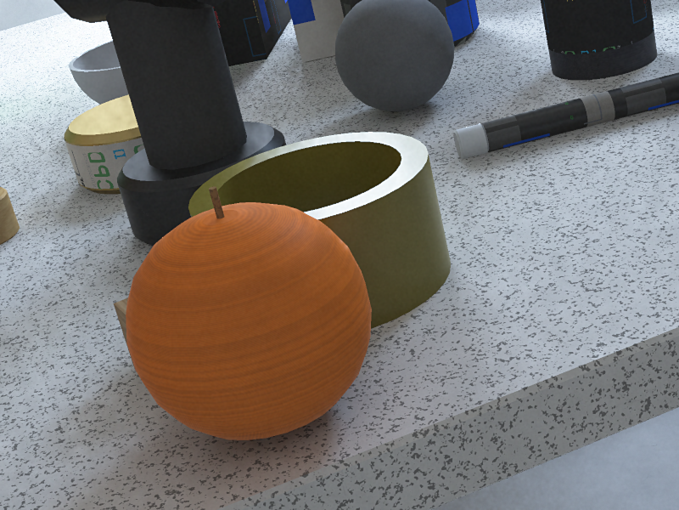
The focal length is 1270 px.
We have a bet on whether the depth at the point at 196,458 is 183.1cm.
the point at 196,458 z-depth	41.9cm.
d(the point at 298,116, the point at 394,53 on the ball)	9.8cm.
